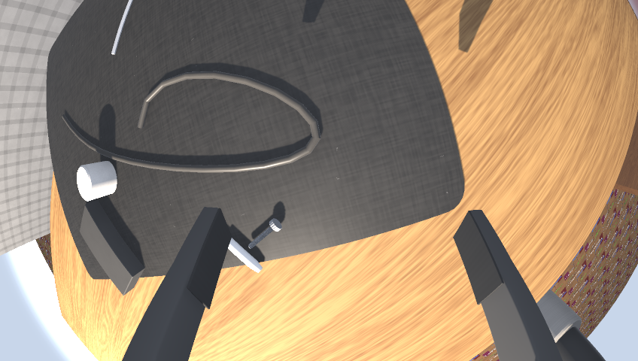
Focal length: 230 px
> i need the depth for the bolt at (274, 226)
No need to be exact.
6 inches
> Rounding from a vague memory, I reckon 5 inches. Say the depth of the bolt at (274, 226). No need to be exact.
6 inches
